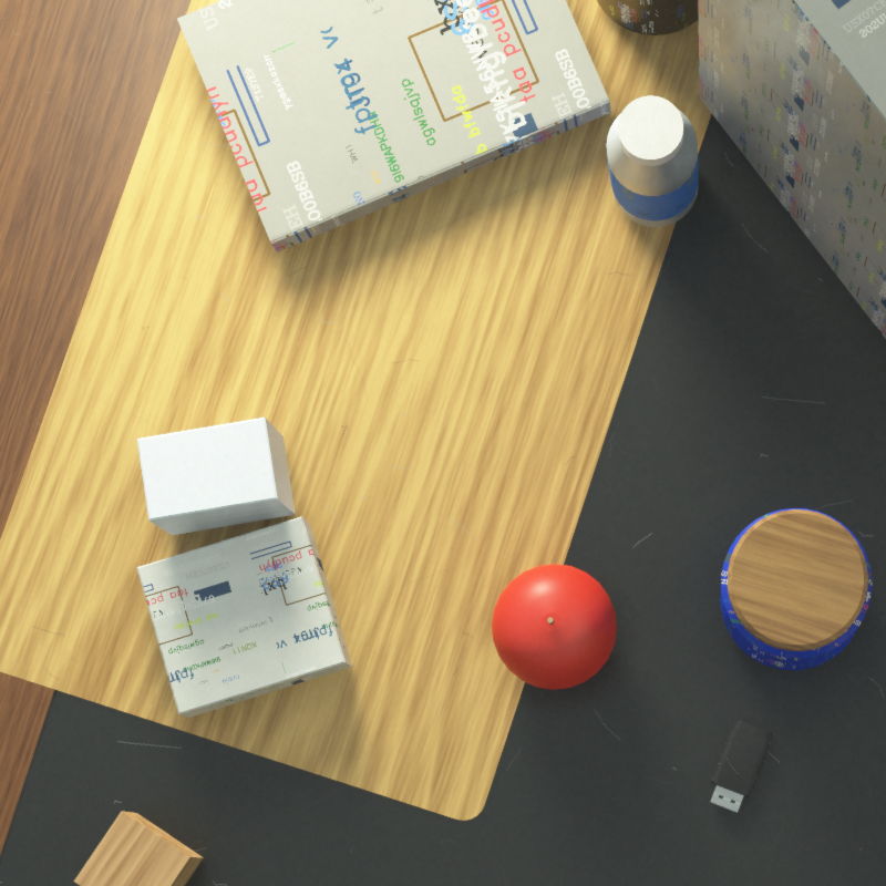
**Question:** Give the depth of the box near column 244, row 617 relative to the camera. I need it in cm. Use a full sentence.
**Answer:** The camera is separated from the box near column 244, row 617 by 149 cm.

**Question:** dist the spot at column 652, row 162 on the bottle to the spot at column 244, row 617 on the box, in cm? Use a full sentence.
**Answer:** From the spot at column 652, row 162 on the bottle to the spot at column 244, row 617 on the box it is 29 cm.

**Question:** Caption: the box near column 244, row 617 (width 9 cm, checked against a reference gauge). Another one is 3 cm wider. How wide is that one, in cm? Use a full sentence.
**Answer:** That would be 12 cm.

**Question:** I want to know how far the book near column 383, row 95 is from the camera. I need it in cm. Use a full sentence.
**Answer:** The distance from the camera to the book near column 383, row 95 is 162 cm.

